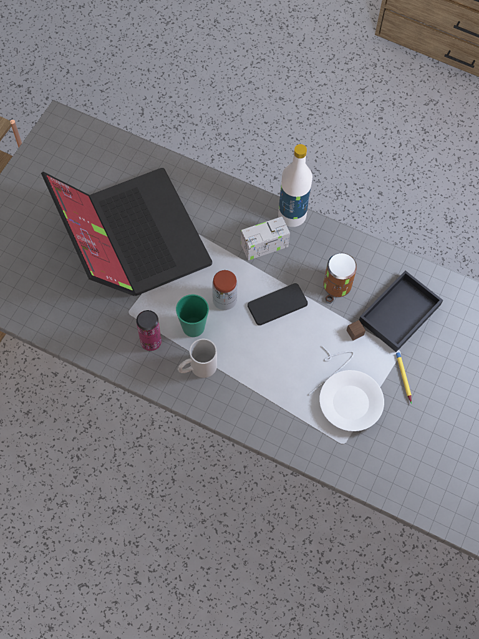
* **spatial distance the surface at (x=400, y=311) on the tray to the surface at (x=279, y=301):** 31 centimetres
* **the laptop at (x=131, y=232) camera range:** 249 centimetres
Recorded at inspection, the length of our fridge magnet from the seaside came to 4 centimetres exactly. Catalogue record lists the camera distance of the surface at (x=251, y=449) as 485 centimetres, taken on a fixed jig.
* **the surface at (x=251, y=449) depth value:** 485 centimetres
